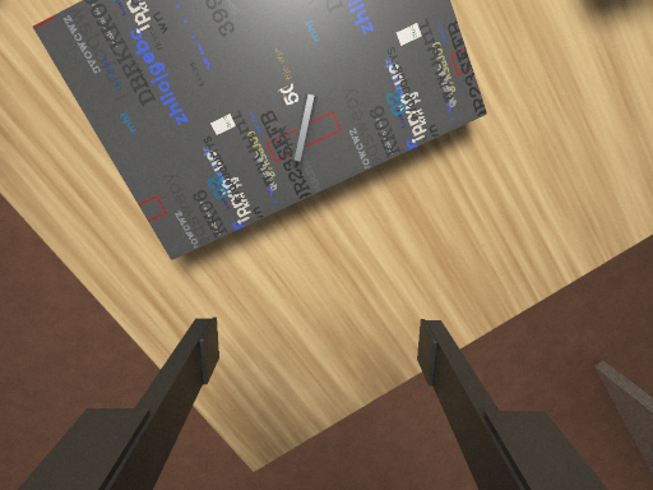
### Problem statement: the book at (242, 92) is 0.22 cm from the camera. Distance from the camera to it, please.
0.22 cm can't be right. It looks like about 0.224 m.

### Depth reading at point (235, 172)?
about 0.235 m

